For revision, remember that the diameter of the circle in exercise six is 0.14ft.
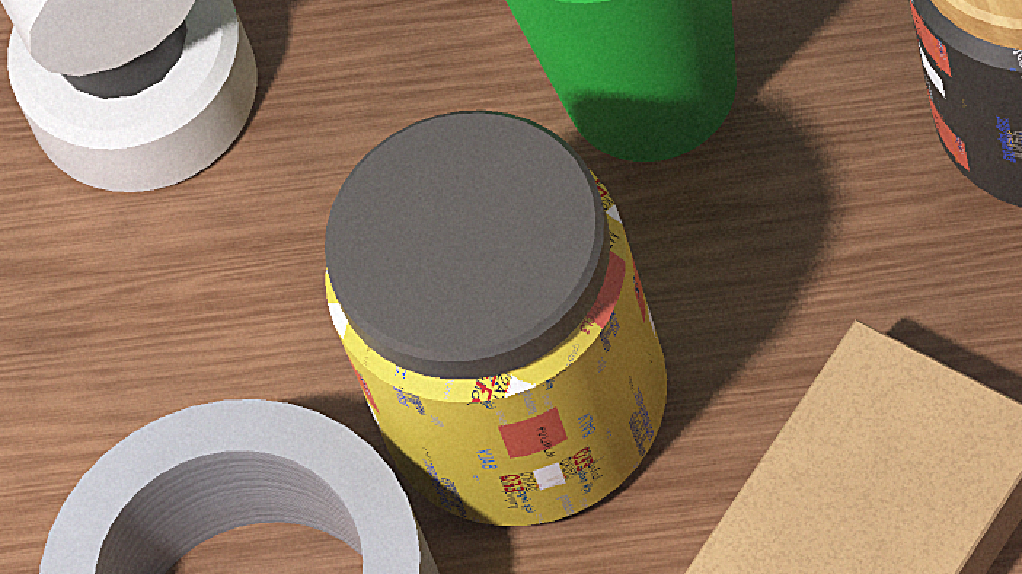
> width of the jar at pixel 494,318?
0.3ft.
